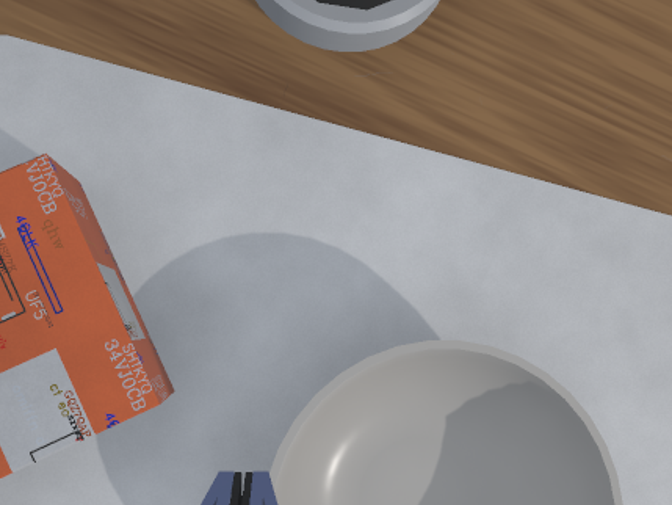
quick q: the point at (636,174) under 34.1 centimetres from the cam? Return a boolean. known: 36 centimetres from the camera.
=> False
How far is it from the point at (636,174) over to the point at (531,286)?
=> About 7.9 centimetres.
